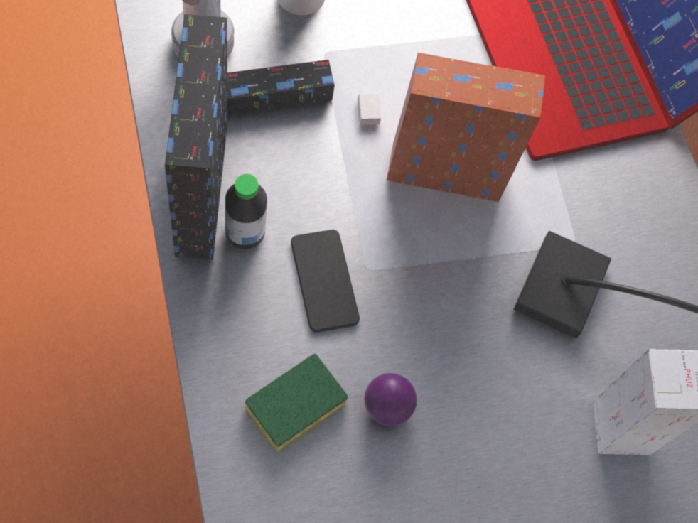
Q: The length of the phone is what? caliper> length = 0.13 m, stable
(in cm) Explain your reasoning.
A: True size ≈ 13.0 cm (your figure)
Answer: 13.0 cm
